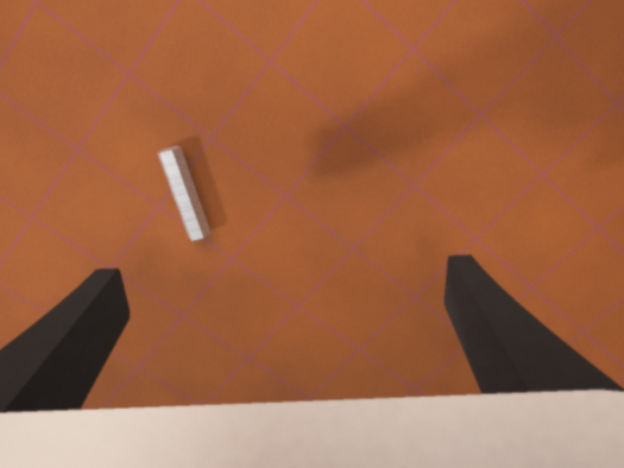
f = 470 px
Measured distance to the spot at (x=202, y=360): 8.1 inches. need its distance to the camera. The camera is separated from the spot at (x=202, y=360) by 8.1 inches.
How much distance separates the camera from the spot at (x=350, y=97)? Relative to the camera, the spot at (x=350, y=97) sits at a depth of 6.4 inches.
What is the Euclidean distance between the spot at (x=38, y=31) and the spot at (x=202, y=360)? The segment joining the spot at (x=38, y=31) and the spot at (x=202, y=360) has a length of 5.4 inches.
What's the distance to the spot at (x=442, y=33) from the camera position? The camera sees the spot at (x=442, y=33) at a depth of 6.1 inches.
